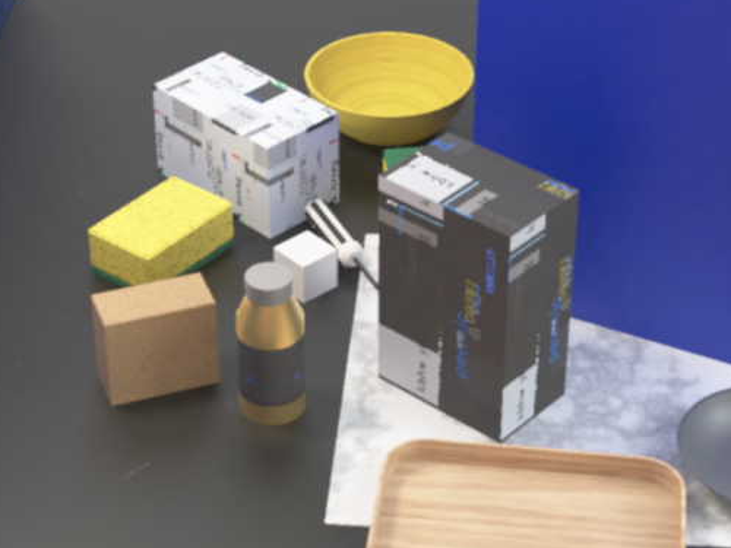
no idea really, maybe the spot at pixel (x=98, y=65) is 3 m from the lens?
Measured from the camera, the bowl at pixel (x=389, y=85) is 1.67 m away.
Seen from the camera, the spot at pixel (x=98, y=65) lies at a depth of 1.72 m.
